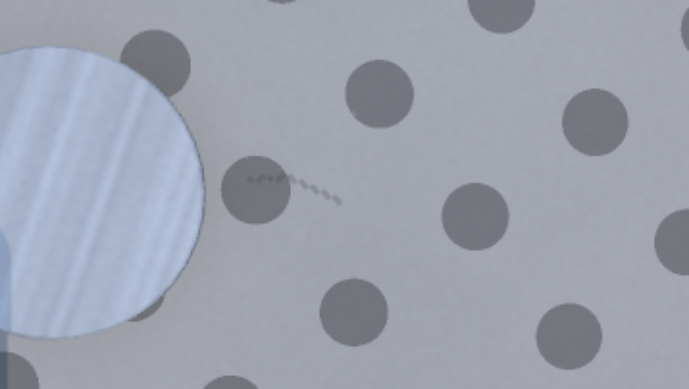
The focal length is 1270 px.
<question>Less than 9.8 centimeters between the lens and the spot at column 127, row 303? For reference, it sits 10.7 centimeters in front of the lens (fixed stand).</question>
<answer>no</answer>
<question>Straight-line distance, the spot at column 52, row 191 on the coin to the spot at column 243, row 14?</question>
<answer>about 2.1 centimeters</answer>
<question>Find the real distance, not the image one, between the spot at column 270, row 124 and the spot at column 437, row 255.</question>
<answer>about 1.8 centimeters</answer>
